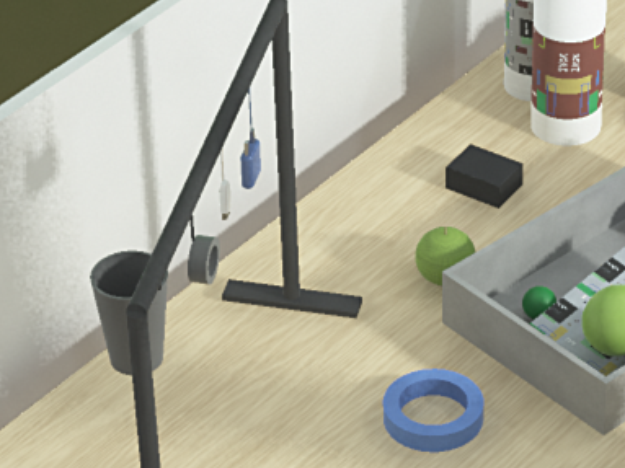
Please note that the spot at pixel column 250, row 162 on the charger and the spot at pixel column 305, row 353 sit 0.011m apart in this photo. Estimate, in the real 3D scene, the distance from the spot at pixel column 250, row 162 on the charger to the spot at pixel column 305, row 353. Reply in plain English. Roughly 0.33m. The 0.011m figure must have the wrong number or unit.
